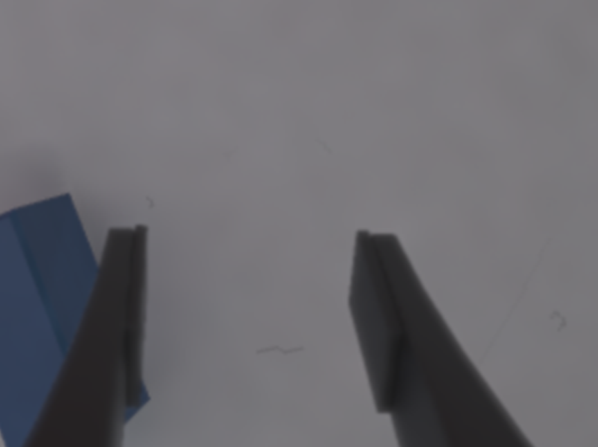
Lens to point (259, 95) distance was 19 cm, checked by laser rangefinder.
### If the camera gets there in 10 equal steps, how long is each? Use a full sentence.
Going by the figure you gave, it's 1.9 cm.

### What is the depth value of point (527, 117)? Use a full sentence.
Seen from the camera, point (527, 117) lies at a depth of 18.2 cm.

